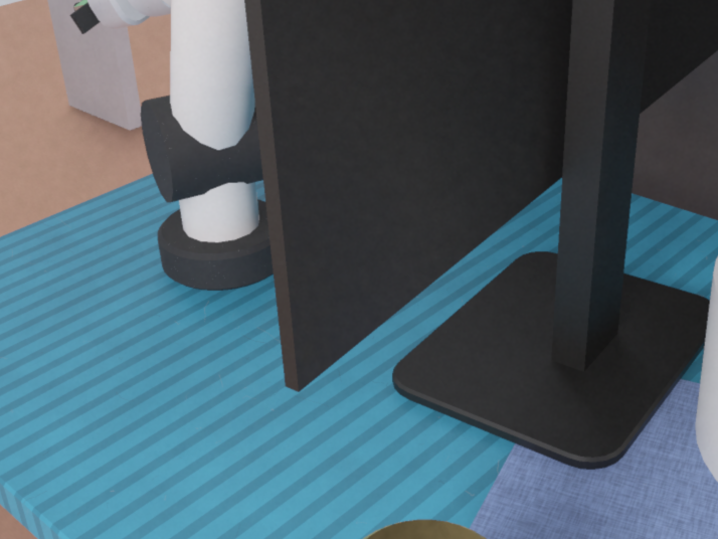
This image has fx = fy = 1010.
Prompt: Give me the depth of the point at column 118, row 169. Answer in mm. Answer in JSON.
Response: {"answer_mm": 3153}

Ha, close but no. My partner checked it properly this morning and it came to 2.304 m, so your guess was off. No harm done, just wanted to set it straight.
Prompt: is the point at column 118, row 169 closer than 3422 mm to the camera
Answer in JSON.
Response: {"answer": true}

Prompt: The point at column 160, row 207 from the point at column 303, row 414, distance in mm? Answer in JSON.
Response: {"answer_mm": 257}

